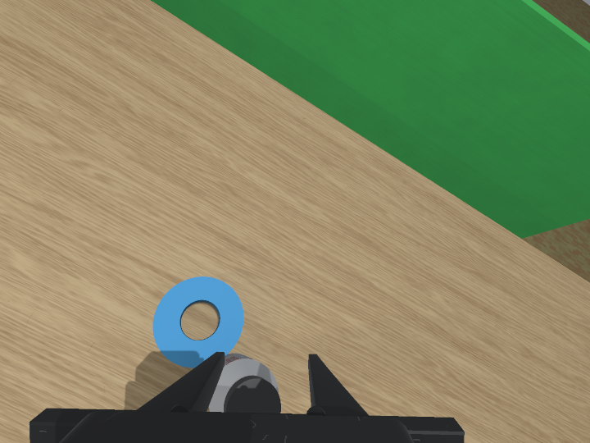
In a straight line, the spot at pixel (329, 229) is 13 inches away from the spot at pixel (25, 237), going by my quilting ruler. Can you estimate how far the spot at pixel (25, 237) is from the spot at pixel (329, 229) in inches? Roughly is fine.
13 inches, as you mentioned.

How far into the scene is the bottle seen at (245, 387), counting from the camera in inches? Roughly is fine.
The camera is 7 inches from the bottle seen at (245, 387).

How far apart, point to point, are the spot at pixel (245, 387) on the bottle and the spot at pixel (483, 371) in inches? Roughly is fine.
14 inches

